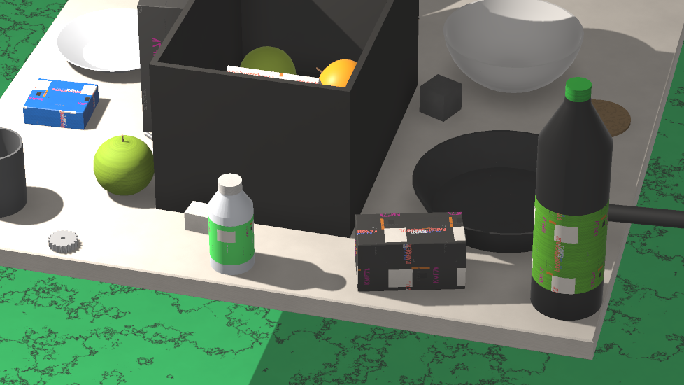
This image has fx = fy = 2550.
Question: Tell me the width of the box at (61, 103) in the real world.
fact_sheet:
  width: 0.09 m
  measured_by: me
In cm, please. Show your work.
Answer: True span: about 9.0 cm, as given
No estimate is needed, so the answer is 9.0 cm.
